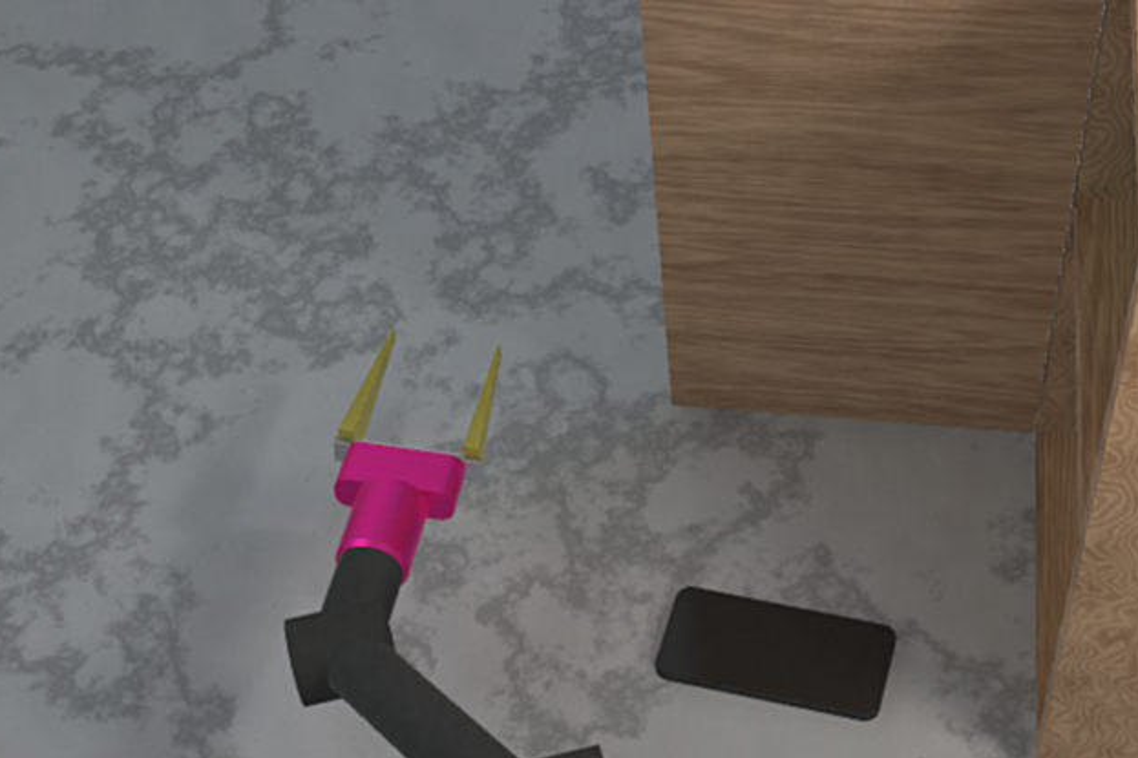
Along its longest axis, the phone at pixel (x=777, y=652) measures 0.16m.
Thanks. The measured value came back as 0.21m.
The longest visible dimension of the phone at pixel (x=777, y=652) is 0.21m.
